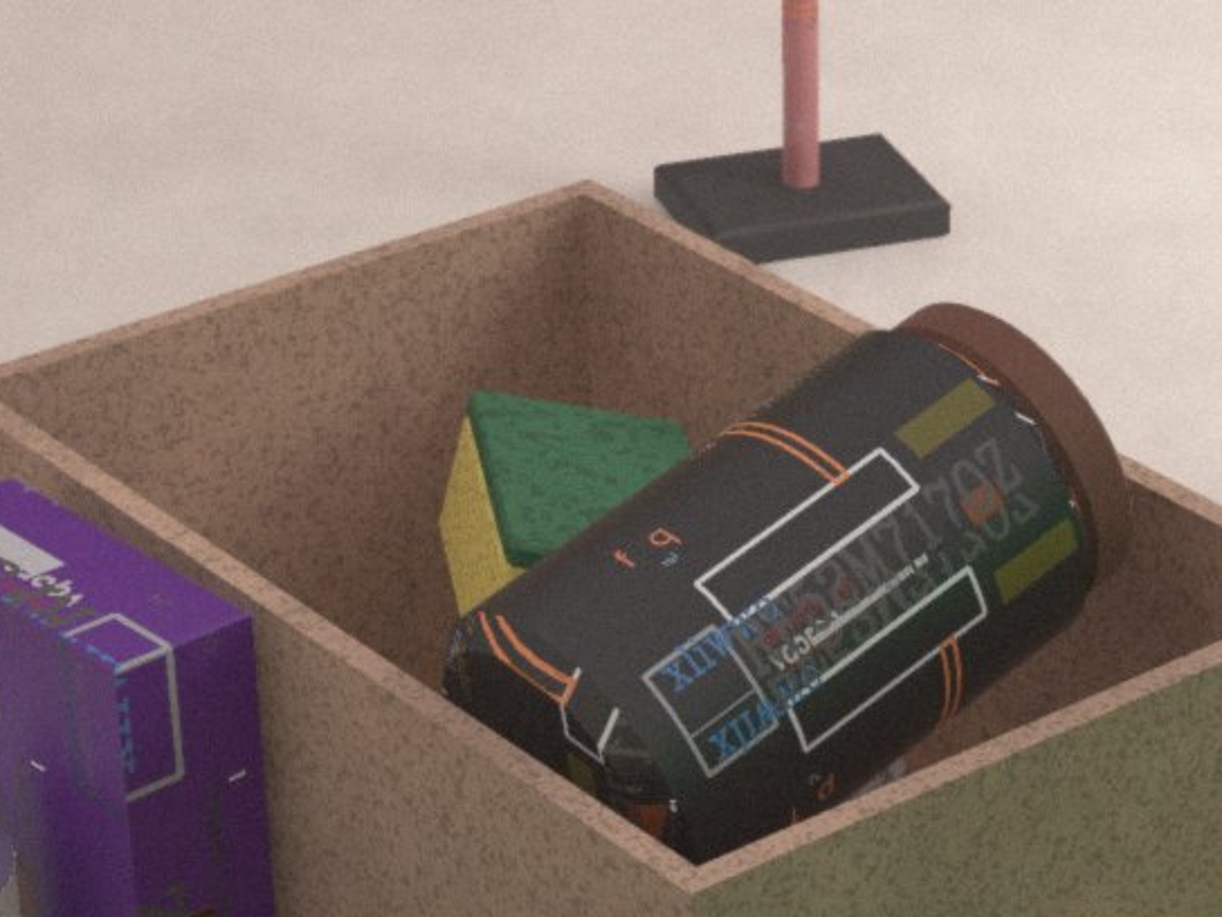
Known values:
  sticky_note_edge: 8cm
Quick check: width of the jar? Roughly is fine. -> ~8cm.
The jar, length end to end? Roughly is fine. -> ~15cm.
